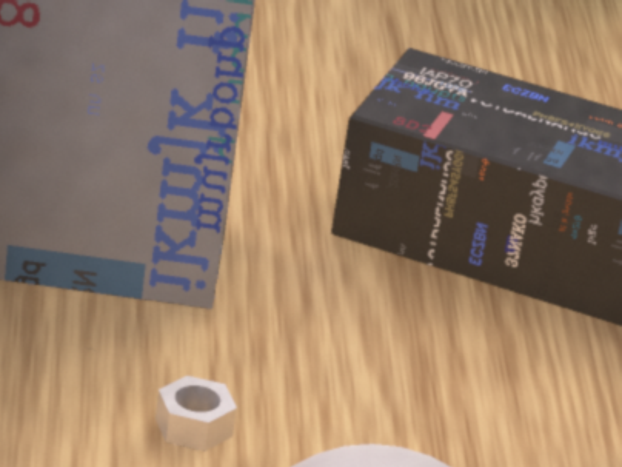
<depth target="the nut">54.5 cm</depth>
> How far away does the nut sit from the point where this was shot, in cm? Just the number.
54.5
